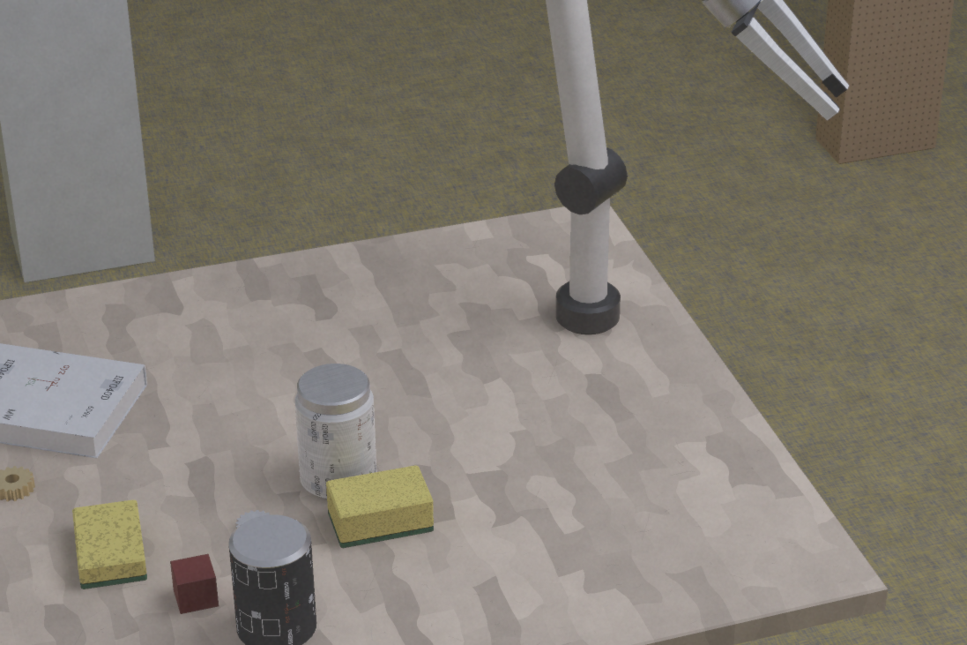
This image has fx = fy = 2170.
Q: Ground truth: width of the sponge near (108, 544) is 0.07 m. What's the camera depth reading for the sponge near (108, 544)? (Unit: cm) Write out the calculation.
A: Physical span ≈ 7.0 cm (as stated)
Edges: (76, 549), (142, 539)
Apparent span = √((142 - 76)² + (549 - 539)²) = 67 px
Distance from the camera = focal length · physical span / apparent span = 2170 · 7.0 / 67 = 226.7 cm
